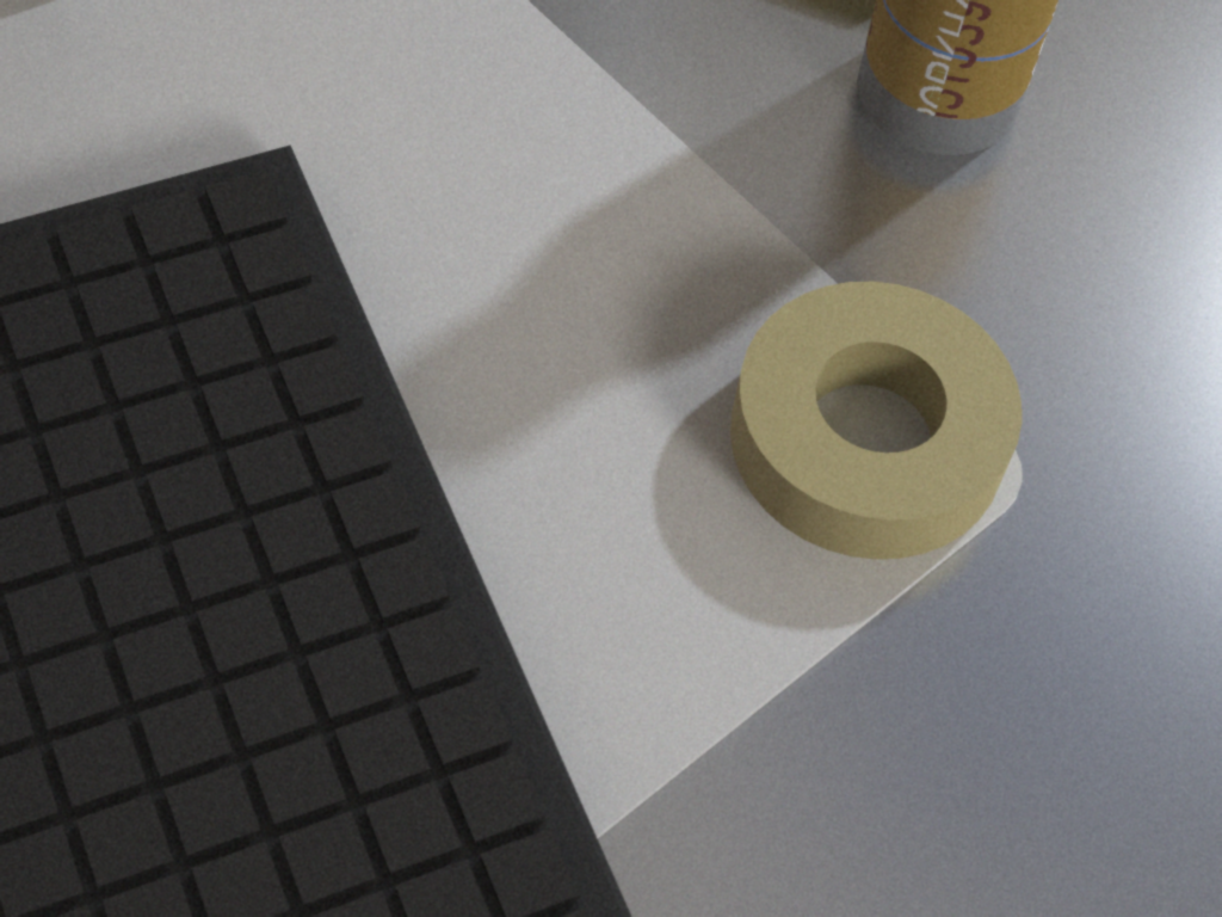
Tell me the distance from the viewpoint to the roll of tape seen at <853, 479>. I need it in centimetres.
51.8 cm.

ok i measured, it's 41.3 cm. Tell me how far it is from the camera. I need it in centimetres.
41.3 cm.

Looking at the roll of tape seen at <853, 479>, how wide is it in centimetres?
5.3 cm.

